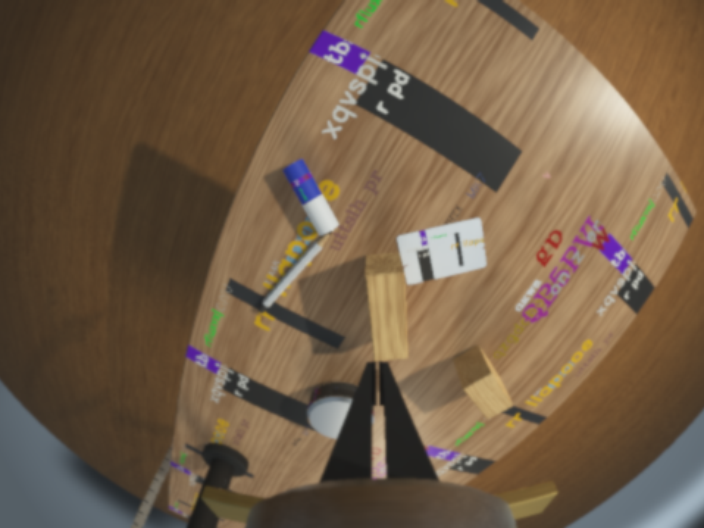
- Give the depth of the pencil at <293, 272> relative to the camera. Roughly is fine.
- about 12 inches
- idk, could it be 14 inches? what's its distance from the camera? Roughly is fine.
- about 12 inches
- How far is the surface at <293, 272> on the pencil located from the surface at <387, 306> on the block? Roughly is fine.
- about 4 inches
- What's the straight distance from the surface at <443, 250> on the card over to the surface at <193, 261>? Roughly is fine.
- about 46 inches
